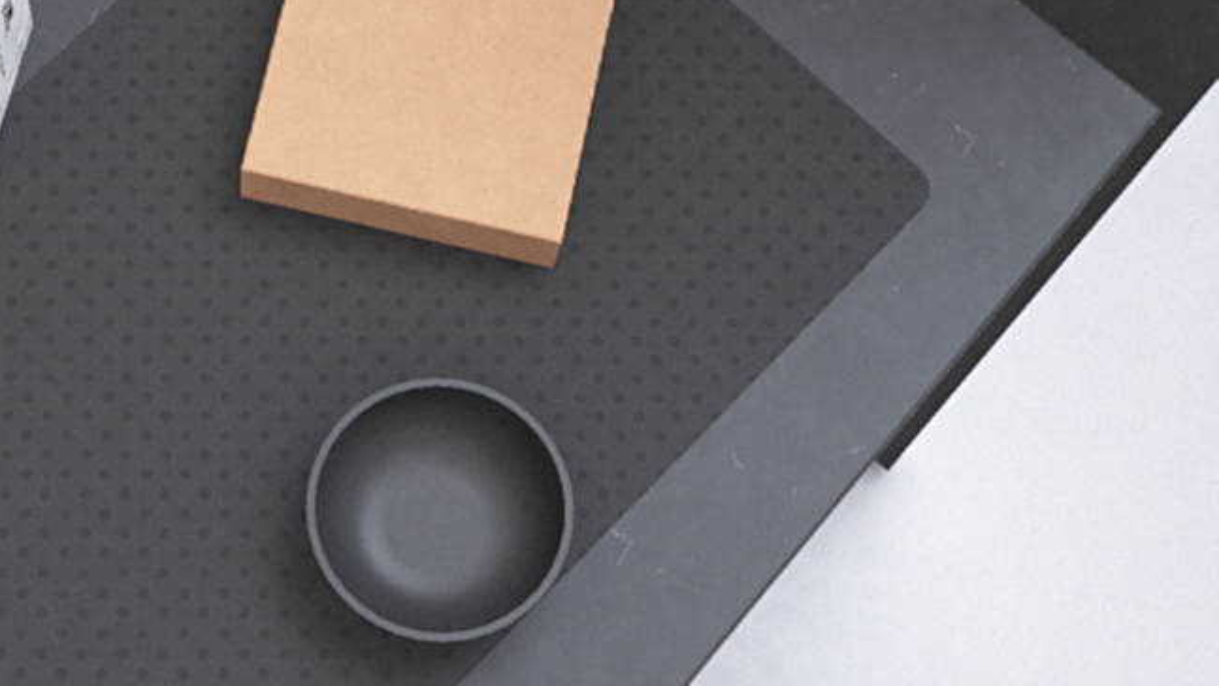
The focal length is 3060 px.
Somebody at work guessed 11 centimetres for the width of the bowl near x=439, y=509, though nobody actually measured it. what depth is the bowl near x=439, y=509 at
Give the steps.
True span ≈ 10.3 cm
Edges: (308, 509), (571, 509)
Span in the image = 571 - 308 = 263 px
Distance = focal length * true span / span in the image = 3060 * 10.3 / 263 = 119.8 cm
